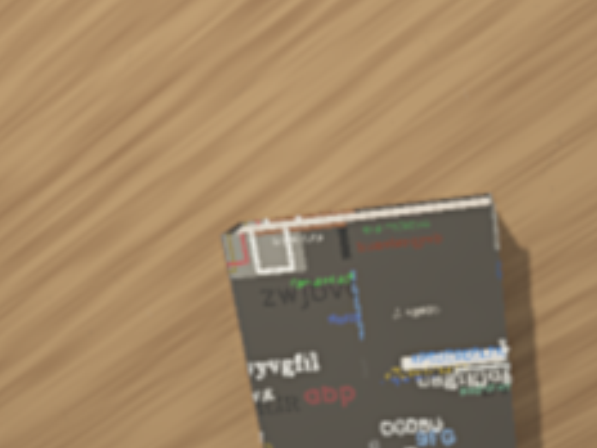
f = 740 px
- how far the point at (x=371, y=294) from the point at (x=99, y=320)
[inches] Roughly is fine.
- 6 in
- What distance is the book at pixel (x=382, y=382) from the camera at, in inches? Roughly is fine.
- 13 in
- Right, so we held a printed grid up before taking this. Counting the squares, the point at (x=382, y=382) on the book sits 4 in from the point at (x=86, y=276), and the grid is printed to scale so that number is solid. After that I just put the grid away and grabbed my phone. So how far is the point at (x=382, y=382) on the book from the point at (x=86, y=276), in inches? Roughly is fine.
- 4 in
